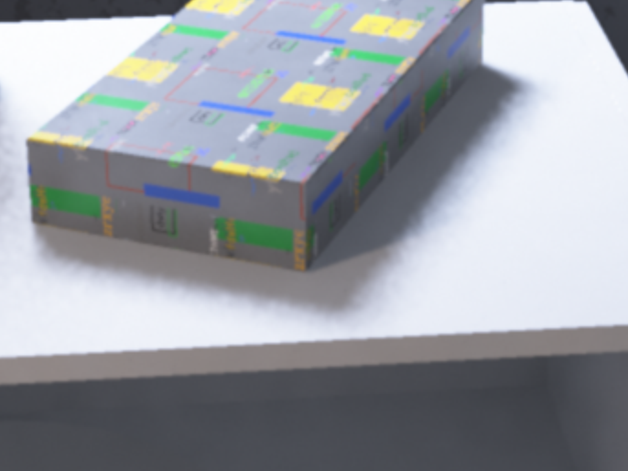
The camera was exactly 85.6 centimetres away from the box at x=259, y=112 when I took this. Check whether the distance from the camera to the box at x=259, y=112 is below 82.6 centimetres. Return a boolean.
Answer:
false
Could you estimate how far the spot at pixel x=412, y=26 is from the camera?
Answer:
That's 93.4 centimetres.
